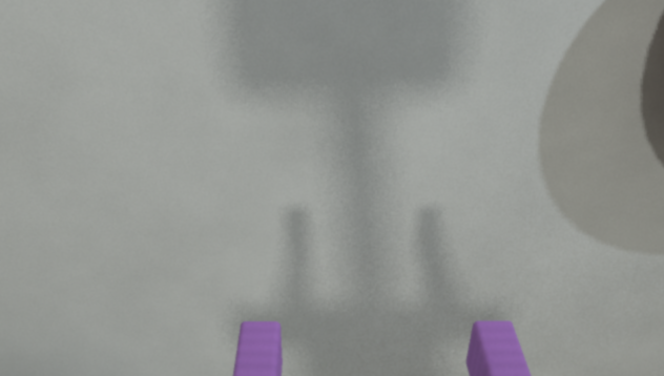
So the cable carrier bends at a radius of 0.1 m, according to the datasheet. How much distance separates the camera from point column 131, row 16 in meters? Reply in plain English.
About 0.164 m.

